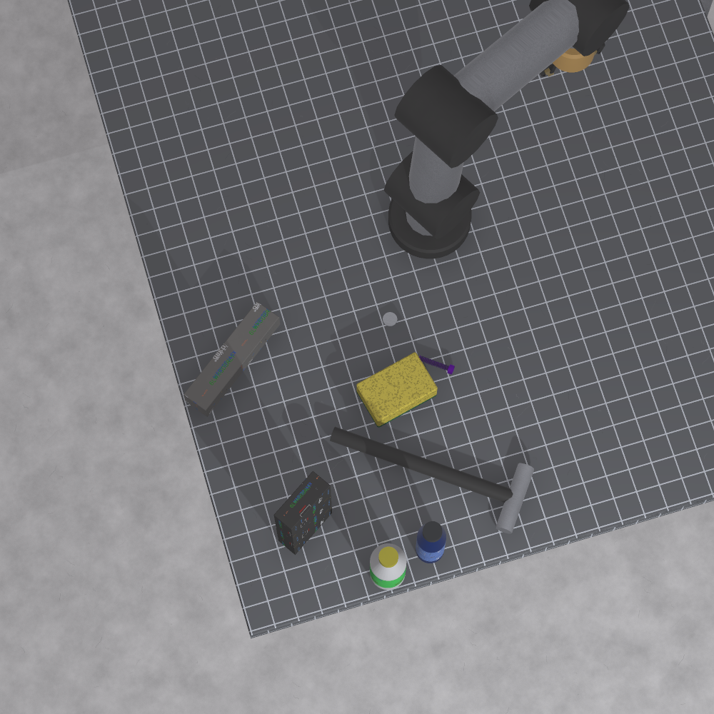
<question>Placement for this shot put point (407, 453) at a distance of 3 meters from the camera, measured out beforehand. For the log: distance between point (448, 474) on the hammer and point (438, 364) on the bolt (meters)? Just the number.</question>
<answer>0.17</answer>
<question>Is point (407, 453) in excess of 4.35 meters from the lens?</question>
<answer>no</answer>
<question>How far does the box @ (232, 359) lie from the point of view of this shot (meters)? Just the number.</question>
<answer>3.03</answer>
